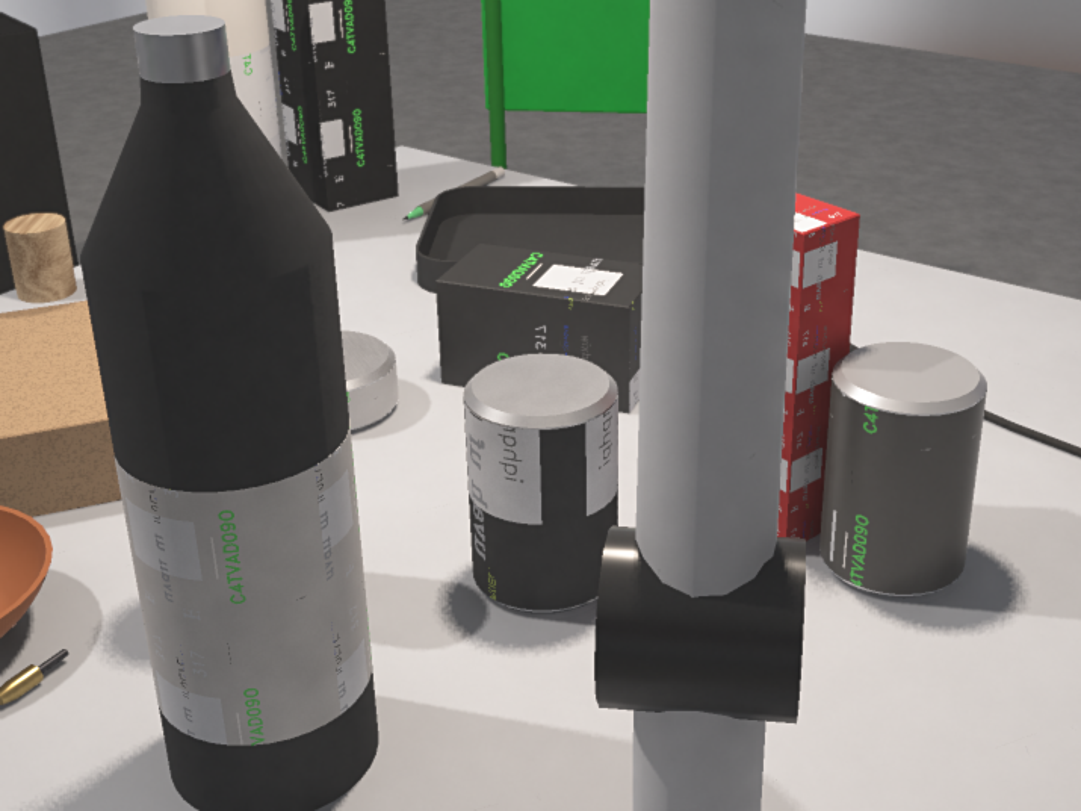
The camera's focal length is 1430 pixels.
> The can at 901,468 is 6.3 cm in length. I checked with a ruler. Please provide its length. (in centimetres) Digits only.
6.3
